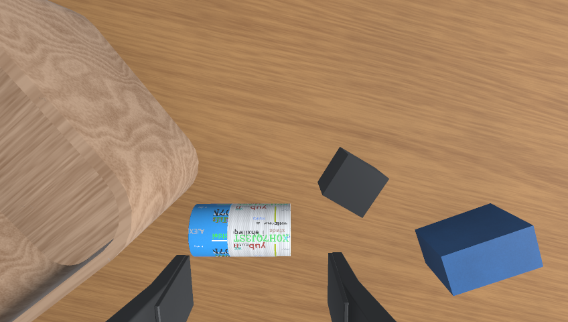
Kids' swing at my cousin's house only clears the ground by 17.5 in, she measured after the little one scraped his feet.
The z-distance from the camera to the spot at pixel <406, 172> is 7.9 in.
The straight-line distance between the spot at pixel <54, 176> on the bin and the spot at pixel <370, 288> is 9.2 in.
